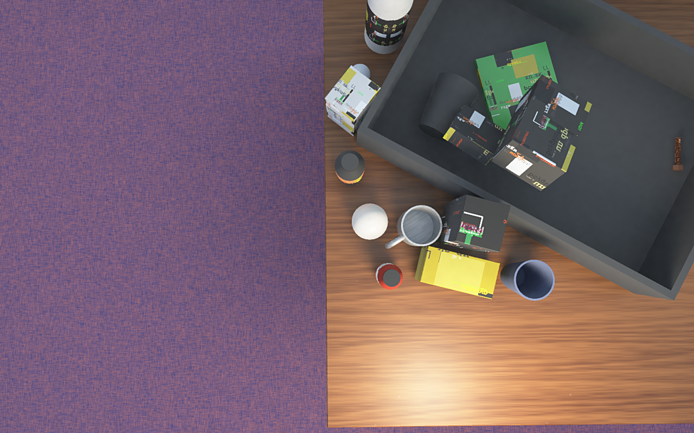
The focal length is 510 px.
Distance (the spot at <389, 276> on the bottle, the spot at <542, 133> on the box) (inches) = 13.3
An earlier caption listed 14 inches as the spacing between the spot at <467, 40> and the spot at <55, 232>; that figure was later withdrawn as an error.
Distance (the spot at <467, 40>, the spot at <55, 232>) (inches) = 59.4
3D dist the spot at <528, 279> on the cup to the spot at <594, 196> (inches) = 8.2
